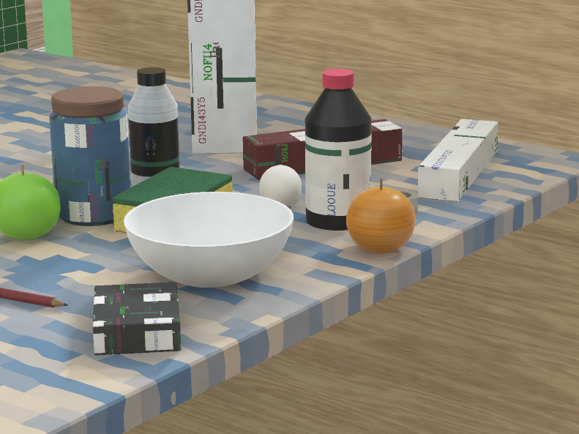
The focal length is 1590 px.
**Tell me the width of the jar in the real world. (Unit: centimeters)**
Around 7 cm.

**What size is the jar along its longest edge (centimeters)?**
Around 14 cm.

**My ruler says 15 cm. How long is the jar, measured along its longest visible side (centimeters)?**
15 cm.

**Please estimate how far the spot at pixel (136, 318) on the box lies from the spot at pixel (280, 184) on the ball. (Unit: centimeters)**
Around 39 cm.

